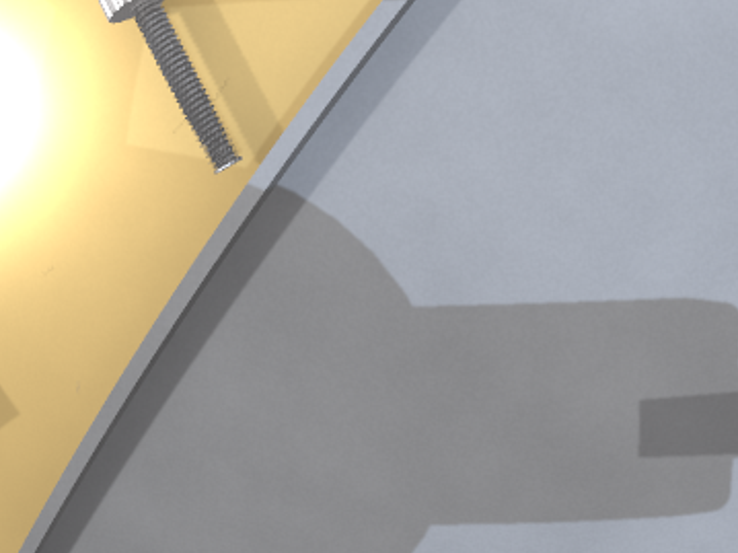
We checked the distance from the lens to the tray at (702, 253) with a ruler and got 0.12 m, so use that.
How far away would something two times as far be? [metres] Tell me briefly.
That comes to 0.24 m.

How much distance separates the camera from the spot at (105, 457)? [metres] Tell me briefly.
It's 0.15 m away.

